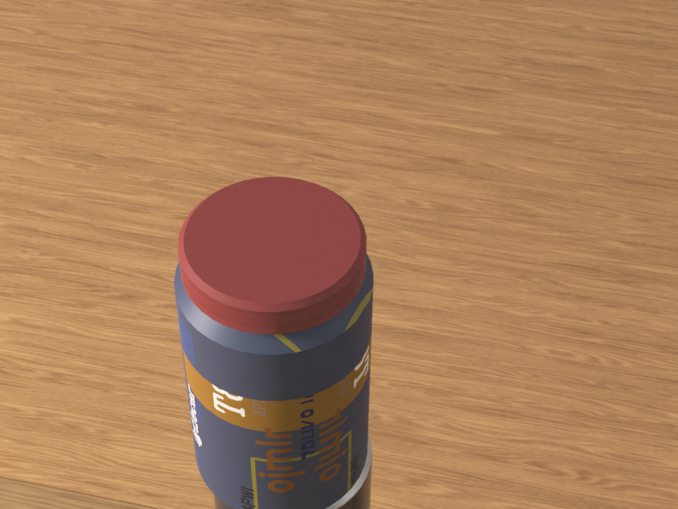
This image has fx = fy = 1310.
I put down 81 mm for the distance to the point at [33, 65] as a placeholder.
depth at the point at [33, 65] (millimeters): 2079
